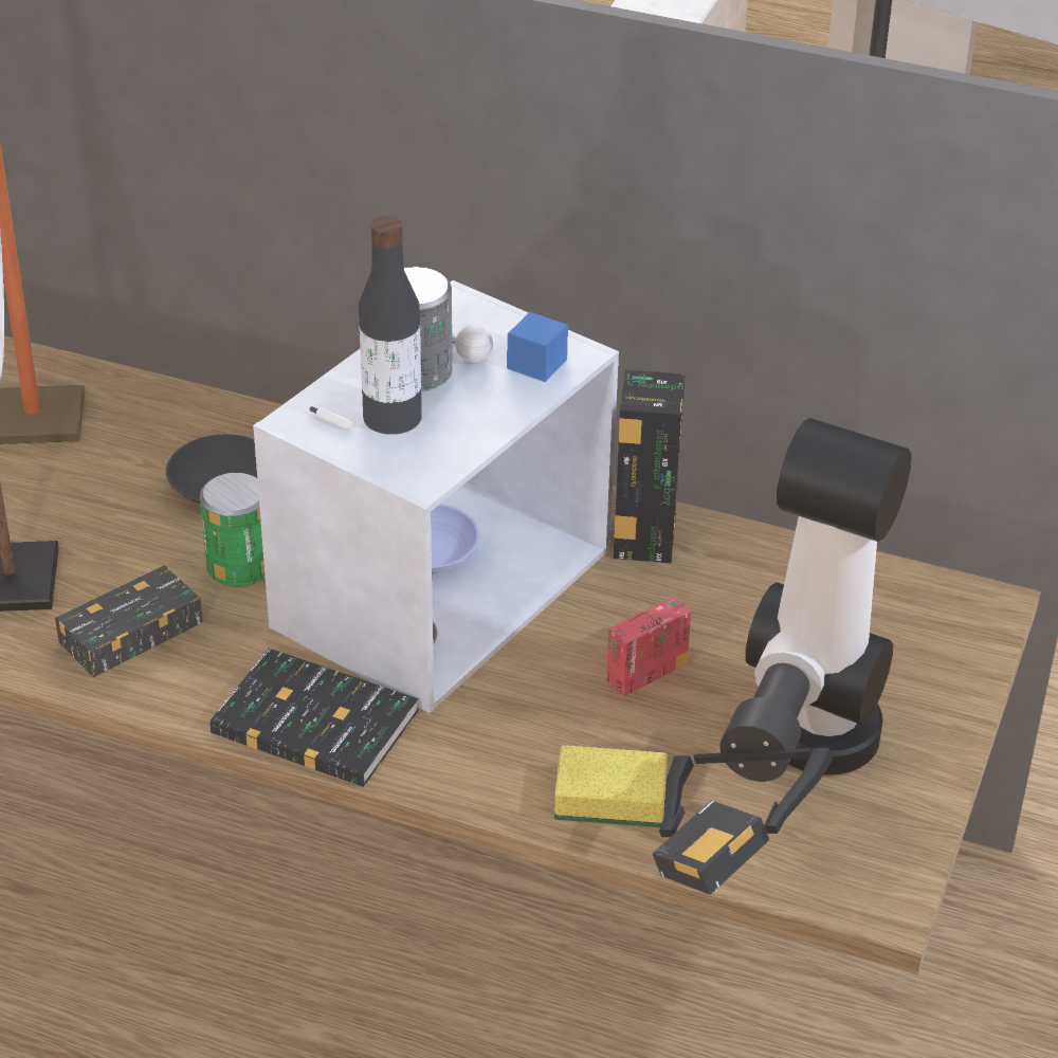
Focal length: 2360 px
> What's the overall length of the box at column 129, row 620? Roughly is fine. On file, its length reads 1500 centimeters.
It looks closer to 15 centimeters, so I'd double-check that 1500 centimeters.
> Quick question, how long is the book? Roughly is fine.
18 centimeters.
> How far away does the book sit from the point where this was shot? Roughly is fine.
245 centimeters.
